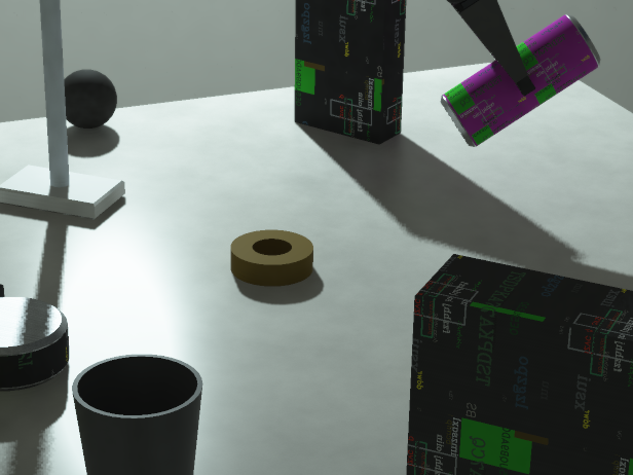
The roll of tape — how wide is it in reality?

about 2.6 in

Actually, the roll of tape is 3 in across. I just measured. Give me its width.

3 in

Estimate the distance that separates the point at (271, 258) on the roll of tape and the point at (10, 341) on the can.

about 11.4 in

